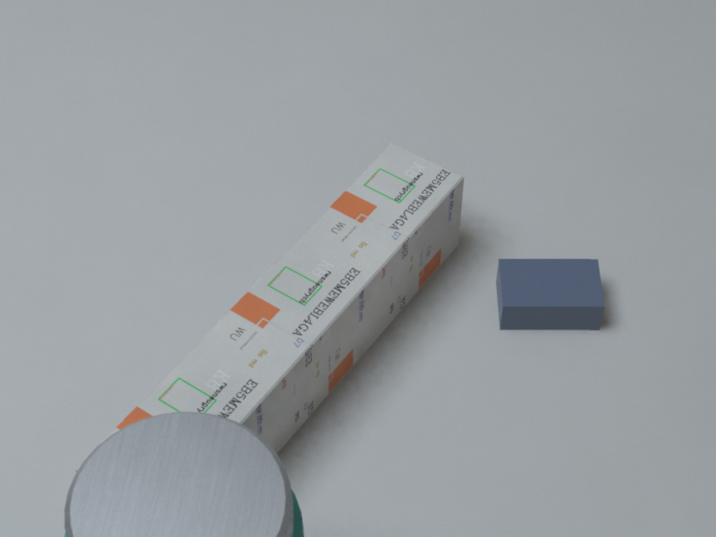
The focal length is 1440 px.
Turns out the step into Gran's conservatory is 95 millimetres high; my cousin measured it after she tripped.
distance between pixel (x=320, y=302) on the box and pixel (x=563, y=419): 110 millimetres
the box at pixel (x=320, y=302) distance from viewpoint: 562 millimetres
